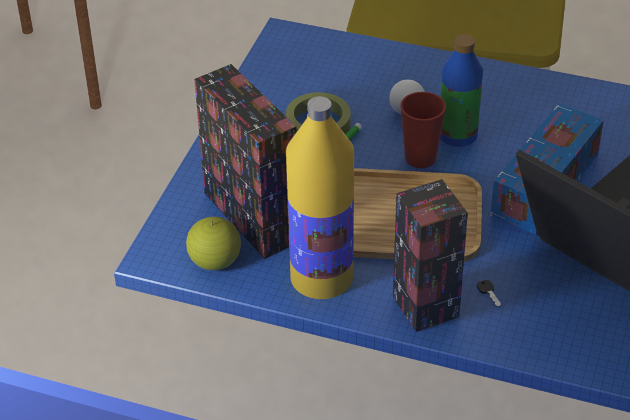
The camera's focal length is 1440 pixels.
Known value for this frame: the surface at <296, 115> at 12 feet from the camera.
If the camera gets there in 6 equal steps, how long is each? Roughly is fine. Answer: 2 feet
